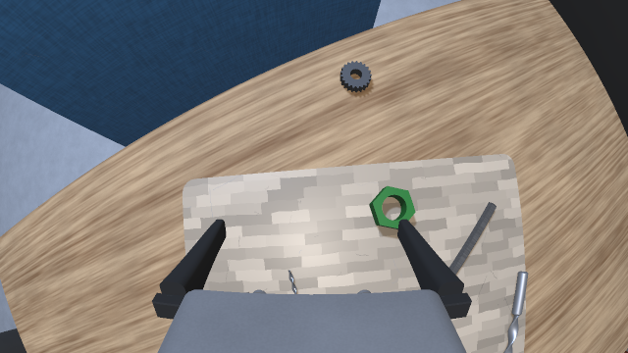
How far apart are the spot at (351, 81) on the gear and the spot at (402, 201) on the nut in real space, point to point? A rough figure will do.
About 11 centimeters
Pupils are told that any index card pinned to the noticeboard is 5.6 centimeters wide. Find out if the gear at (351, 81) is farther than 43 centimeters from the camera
Nope
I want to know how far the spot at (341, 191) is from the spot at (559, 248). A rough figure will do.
About 25 centimeters
